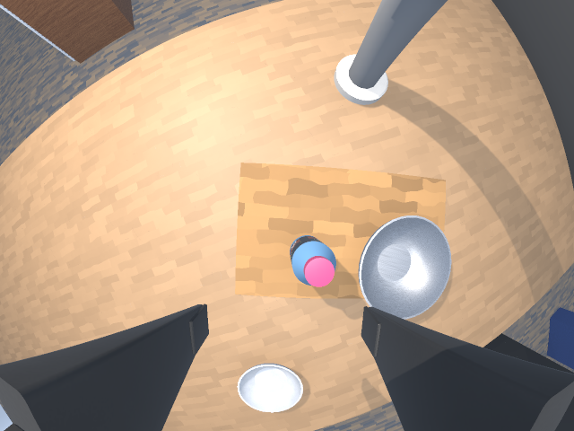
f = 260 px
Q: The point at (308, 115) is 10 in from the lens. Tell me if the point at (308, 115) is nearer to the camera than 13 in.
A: yes
